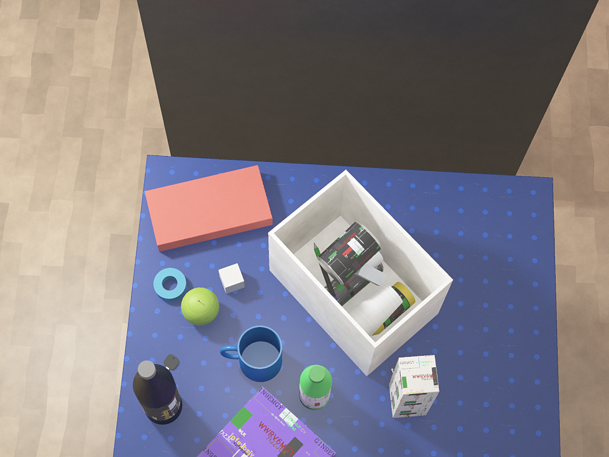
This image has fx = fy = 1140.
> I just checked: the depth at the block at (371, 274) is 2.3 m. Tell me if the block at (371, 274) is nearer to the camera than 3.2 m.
Yes.
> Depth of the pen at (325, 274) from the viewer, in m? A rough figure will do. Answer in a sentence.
It's 2.3 m away.
